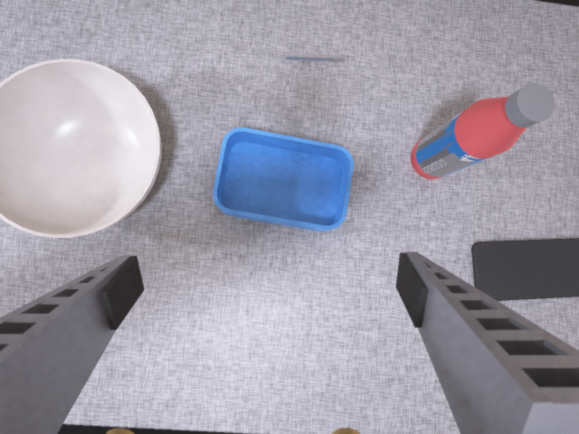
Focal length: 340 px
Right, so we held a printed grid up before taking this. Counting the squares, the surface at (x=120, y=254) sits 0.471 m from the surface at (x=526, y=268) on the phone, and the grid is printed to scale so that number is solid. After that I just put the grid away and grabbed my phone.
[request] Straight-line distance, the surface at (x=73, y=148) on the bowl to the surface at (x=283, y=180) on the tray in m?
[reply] From the surface at (x=73, y=148) on the bowl to the surface at (x=283, y=180) on the tray it is 0.238 m.
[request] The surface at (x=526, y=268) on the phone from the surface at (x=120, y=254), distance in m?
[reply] From the surface at (x=526, y=268) on the phone to the surface at (x=120, y=254) it is 0.471 m.
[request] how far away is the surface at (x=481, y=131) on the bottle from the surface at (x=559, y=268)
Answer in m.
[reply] Measured point to point, the surface at (x=481, y=131) on the bottle and the surface at (x=559, y=268) are 0.239 m apart.
